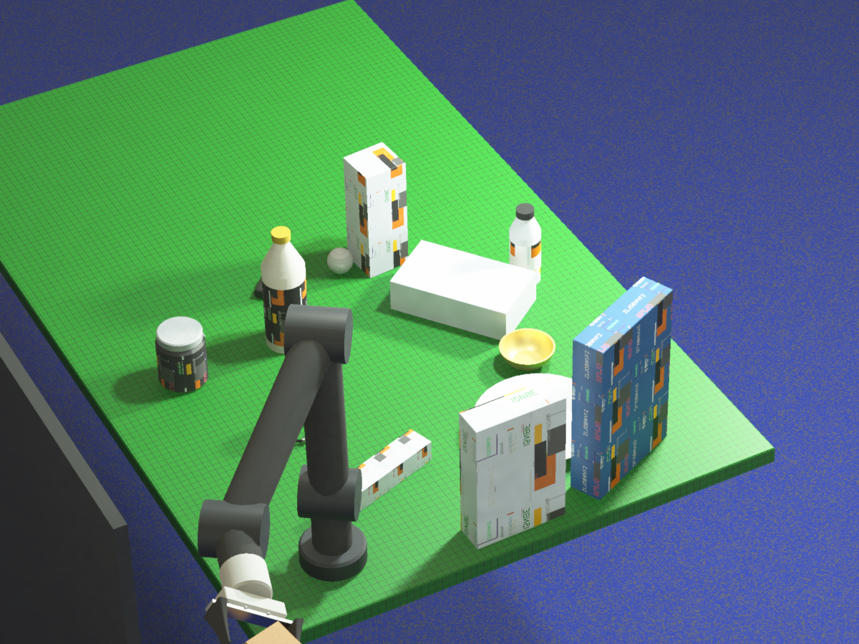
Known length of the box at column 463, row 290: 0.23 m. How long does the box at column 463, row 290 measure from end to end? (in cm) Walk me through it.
Real span = 23.0 cm, as given
Answer: 23.0 cm
